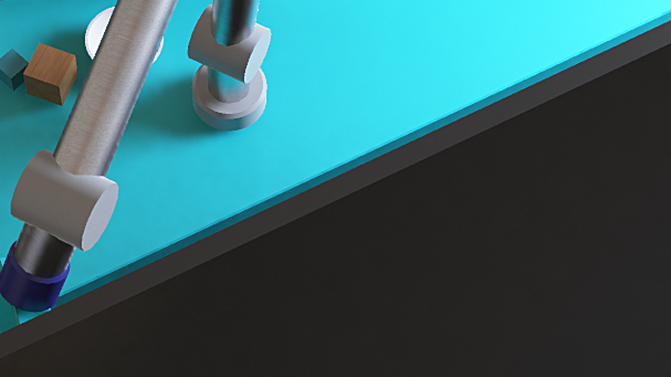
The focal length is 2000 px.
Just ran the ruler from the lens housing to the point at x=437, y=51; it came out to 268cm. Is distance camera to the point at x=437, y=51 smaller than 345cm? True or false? True.
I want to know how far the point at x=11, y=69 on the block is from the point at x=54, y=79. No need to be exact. I get 7cm.
